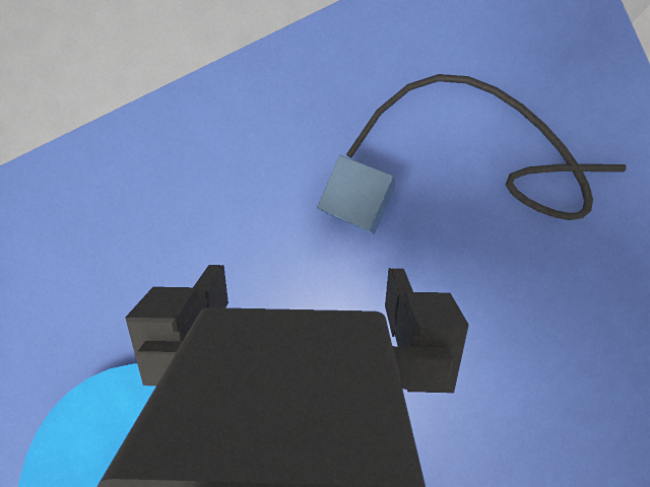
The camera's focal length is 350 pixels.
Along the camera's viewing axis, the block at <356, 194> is 0.223 m out.
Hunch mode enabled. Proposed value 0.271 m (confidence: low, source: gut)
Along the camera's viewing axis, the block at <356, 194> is 0.223 m out.
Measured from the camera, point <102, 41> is 1.147 m away.
